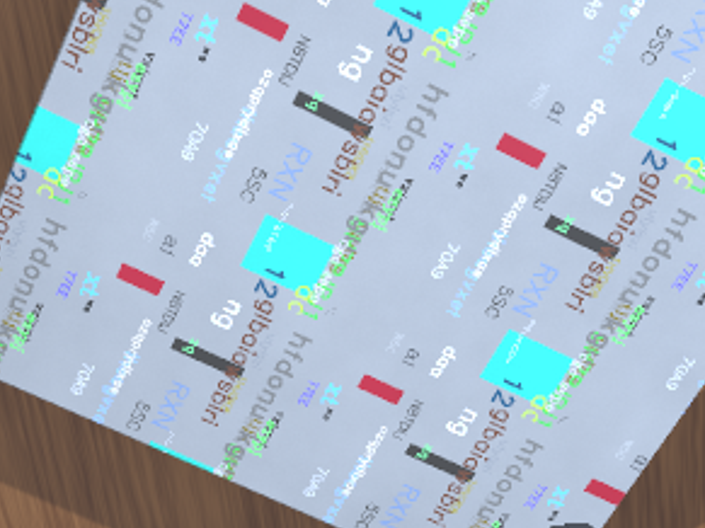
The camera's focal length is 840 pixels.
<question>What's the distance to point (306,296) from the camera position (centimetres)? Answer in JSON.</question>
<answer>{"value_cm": 28}</answer>
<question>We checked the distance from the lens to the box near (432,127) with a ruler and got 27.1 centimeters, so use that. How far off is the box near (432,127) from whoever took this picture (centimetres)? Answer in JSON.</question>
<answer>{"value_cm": 27.1}</answer>
